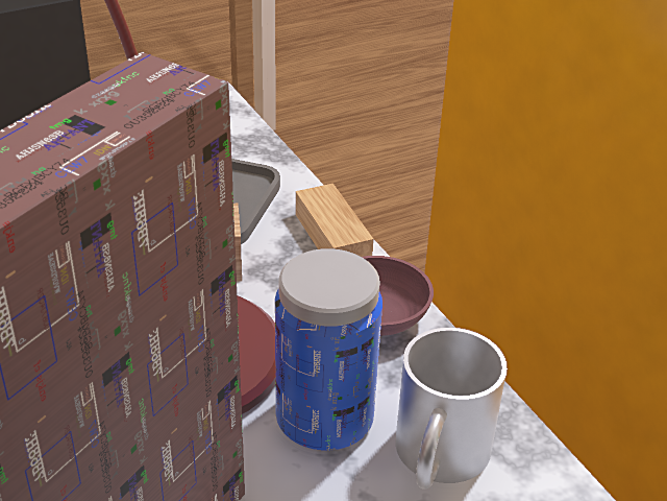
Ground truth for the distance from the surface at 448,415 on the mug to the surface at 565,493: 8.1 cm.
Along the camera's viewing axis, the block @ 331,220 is 66.3 cm out.
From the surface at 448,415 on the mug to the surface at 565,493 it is 8.1 cm.
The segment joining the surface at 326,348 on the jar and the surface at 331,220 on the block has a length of 19.3 cm.
